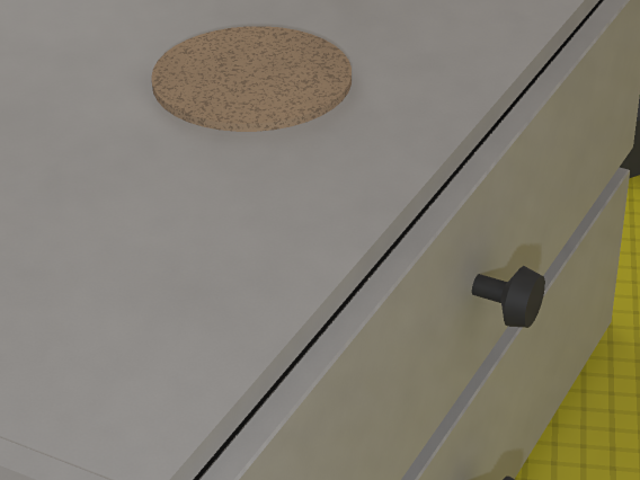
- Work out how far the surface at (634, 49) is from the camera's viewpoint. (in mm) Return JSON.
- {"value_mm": 847}
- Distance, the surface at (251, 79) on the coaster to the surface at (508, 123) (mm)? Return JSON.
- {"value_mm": 117}
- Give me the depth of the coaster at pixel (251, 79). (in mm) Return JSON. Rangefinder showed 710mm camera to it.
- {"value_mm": 710}
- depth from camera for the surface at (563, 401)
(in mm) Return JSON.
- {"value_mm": 934}
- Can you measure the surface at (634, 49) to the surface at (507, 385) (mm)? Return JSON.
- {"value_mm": 197}
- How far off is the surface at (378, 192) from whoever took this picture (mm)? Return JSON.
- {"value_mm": 640}
